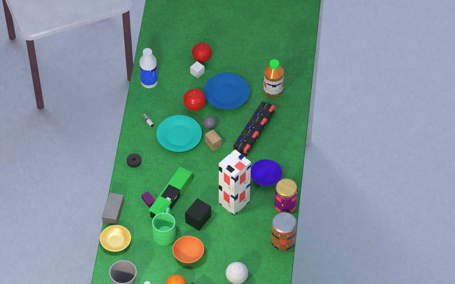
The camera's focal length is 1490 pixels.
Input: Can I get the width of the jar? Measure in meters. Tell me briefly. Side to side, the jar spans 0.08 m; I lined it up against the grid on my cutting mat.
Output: The answer is 0.08 metres.
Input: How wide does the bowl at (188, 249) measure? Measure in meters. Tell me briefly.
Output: 0.11 metres wide.
